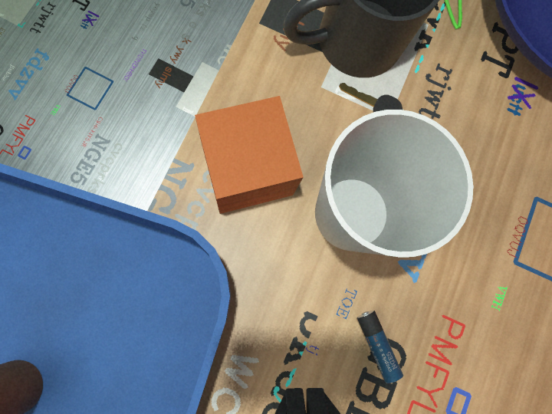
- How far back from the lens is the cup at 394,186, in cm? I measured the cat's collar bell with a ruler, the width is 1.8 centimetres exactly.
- 33.9 cm
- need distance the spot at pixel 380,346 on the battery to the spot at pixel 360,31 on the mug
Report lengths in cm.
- 22.3 cm
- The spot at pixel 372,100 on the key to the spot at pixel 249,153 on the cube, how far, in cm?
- 13.2 cm
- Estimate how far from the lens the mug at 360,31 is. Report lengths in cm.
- 32.4 cm
